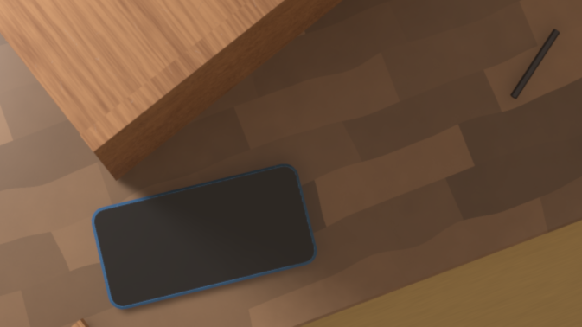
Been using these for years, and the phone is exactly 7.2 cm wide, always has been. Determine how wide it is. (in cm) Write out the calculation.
Physical size ≈ 7.2 cm, as given
No estimate is needed, so the answer is 7.2 cm.
